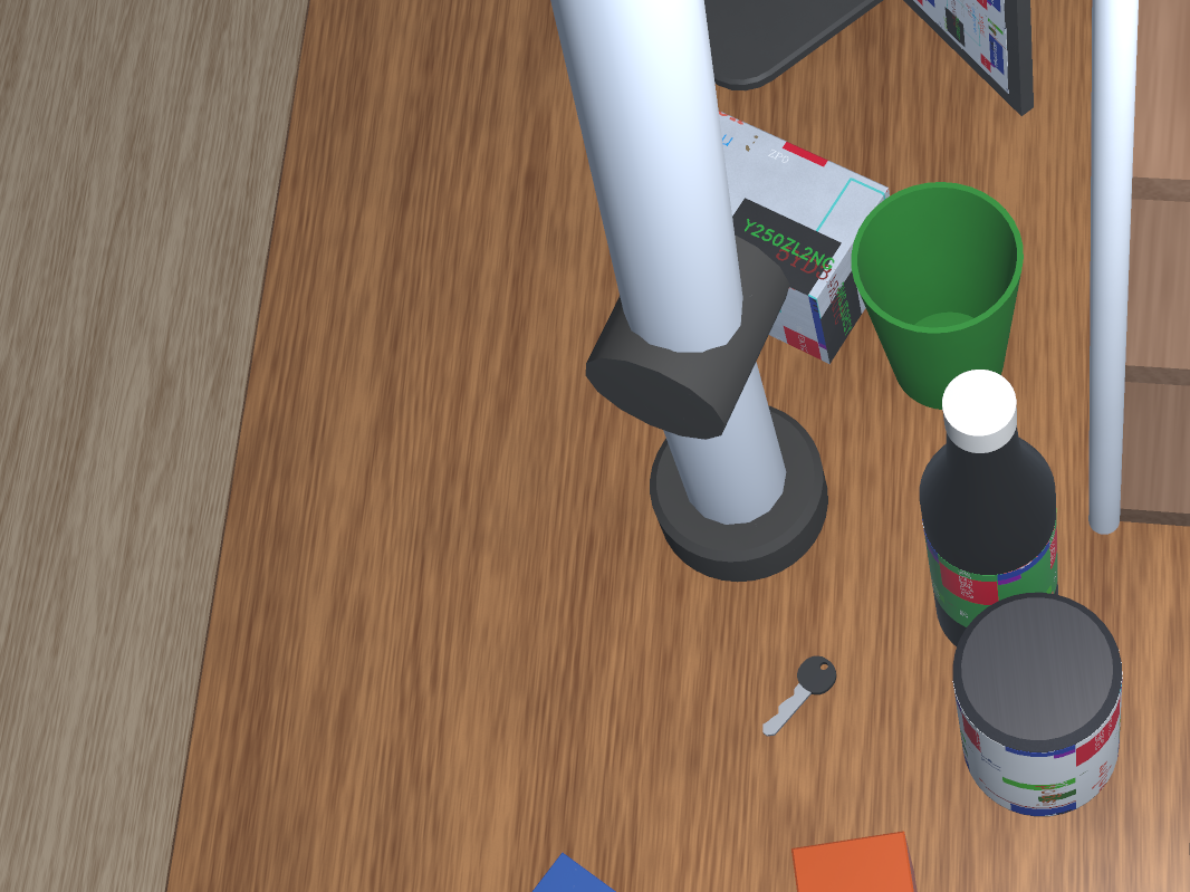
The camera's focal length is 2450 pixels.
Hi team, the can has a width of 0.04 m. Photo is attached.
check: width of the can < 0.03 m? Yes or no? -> no
